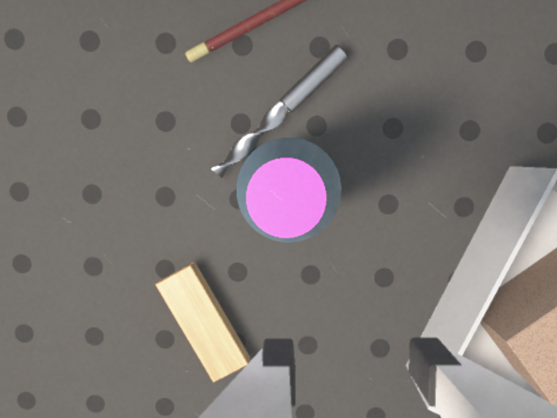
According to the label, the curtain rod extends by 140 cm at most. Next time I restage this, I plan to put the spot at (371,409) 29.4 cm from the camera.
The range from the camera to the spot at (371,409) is 36.7 cm.
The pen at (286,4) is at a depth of 33.6 cm.
